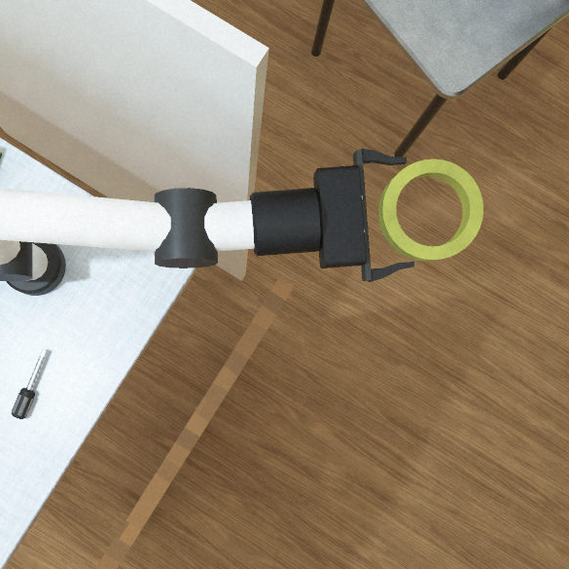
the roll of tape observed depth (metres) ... 0.712
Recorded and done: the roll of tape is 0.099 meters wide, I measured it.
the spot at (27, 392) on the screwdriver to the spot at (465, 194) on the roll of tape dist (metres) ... 0.591
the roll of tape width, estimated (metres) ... 0.099
